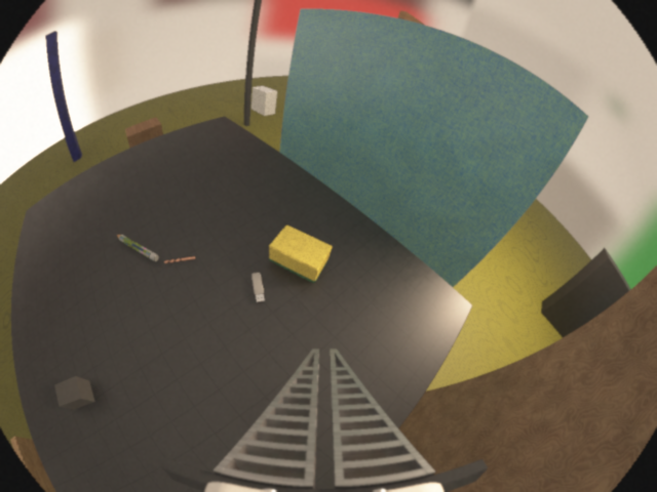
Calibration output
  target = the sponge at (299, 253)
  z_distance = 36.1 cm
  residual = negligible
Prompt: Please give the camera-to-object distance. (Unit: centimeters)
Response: The camera is 36.1 cm from the sponge at (299, 253).

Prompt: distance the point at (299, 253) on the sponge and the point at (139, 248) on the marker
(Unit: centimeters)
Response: It comes to 30.1 cm.

